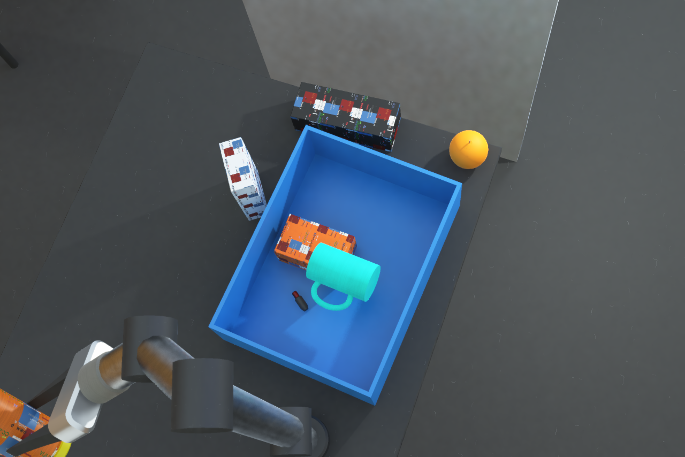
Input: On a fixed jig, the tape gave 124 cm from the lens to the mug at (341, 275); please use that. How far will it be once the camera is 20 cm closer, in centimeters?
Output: That would be 104 cm.
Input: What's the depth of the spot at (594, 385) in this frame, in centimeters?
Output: That's 198.4 cm.
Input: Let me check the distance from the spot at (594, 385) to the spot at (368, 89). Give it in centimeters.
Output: Straight line: 83.5 cm.
